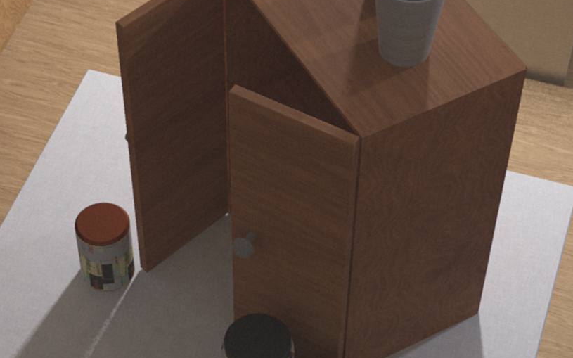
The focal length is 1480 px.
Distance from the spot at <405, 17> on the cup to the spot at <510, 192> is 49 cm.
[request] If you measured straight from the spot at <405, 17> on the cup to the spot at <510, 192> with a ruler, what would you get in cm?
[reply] 49
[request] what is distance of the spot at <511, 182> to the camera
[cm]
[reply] 168
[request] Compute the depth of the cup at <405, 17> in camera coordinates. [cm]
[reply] 123
